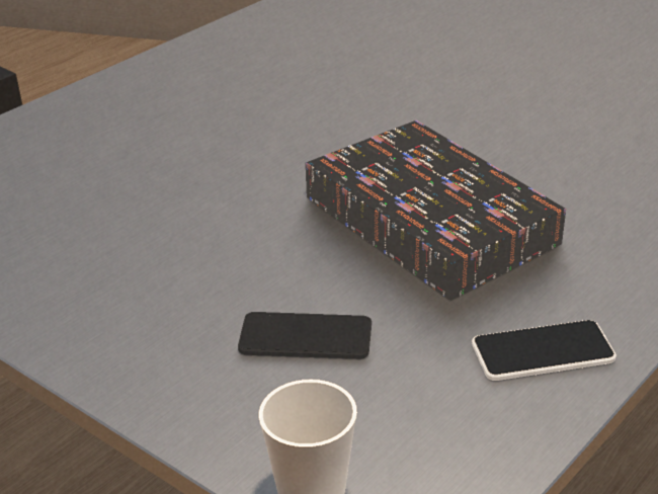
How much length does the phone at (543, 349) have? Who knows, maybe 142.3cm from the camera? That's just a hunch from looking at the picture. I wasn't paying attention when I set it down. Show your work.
Depth ~ 124.0 cm
Edge pixels: (478, 359), (606, 341)
Apparent size = sqrt((606 - 478)**2 + (359 - 341)**2) = 129 px
Focal length ~ 1130 px
Physical size = depth * apparent size / focal length = 124.0 * 129 / 1130 = 14.2 cm
